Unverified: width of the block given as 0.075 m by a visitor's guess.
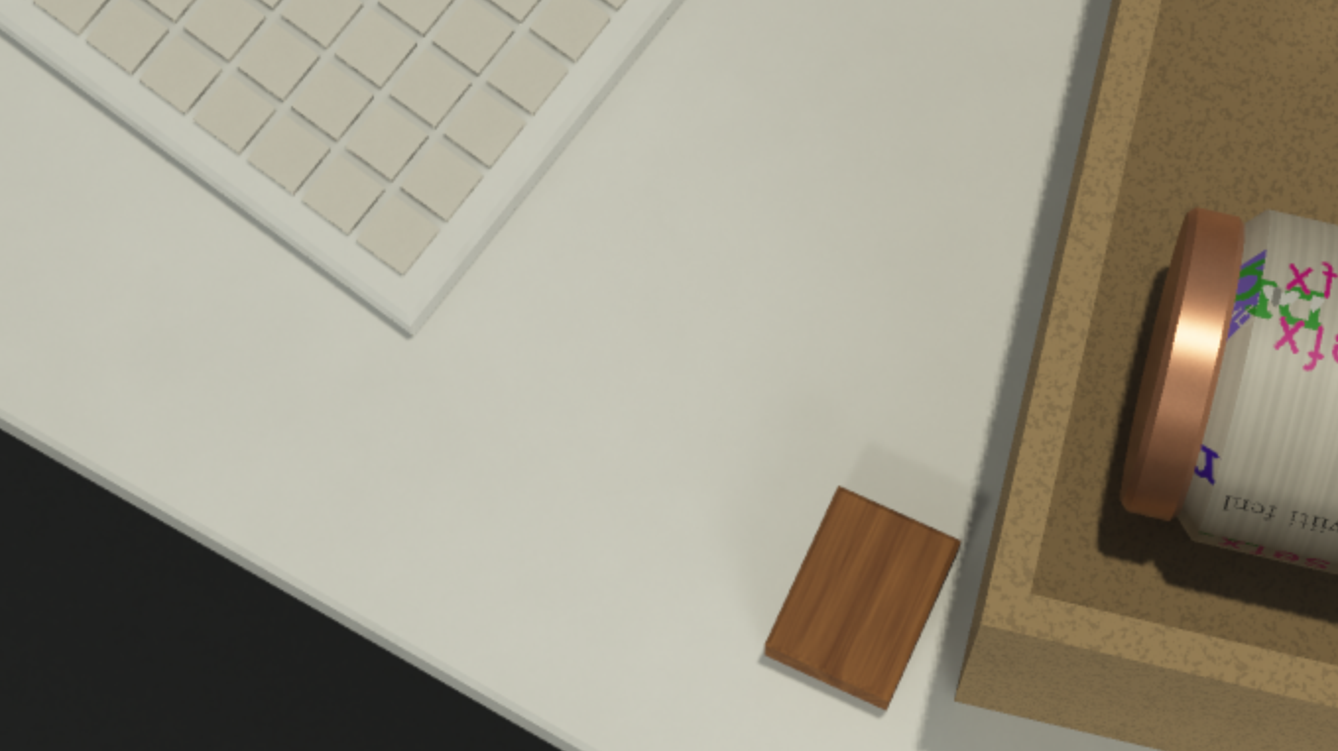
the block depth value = 0.971 m
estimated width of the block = 0.036 m
